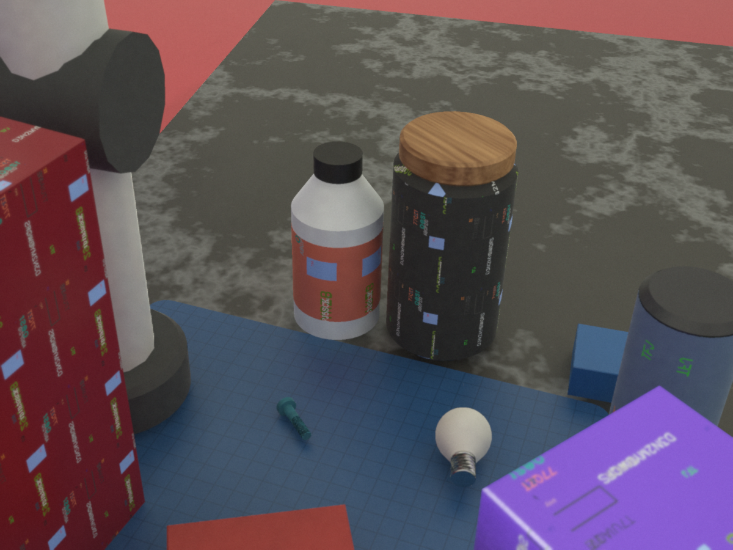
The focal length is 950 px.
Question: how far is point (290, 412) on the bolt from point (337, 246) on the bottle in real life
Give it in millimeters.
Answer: Roughly 104 mm.

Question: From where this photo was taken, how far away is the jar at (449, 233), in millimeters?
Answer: The jar at (449, 233) sits about 543 mm away.

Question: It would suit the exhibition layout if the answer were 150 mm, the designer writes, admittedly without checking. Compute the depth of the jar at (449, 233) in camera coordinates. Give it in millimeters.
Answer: Somewhere near 543 mm.

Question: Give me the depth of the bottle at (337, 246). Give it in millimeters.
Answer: Estimated at 578 mm.

